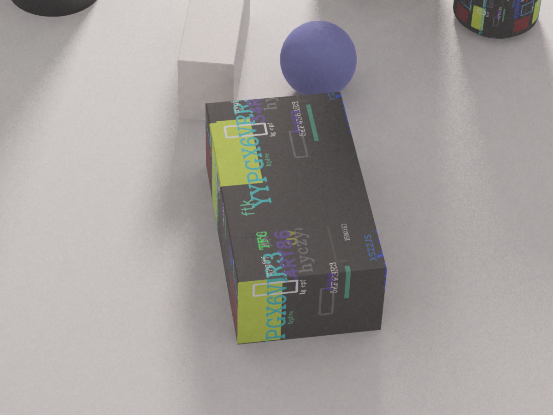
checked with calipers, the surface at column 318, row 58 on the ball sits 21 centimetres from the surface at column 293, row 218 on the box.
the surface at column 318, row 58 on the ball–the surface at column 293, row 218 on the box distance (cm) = 21
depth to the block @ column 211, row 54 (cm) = 146.6
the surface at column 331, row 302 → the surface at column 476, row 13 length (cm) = 39
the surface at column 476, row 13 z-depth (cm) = 157.3
